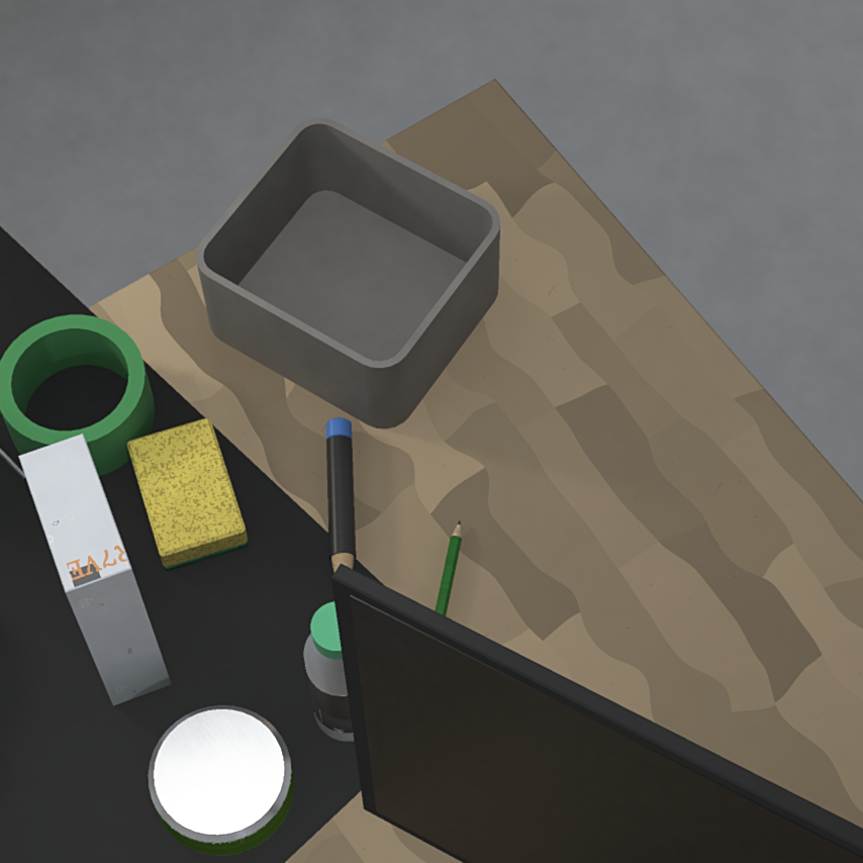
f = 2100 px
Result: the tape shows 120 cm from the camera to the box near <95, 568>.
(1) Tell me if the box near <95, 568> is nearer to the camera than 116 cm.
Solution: no
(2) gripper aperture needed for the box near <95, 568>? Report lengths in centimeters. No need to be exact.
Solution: about 4 cm
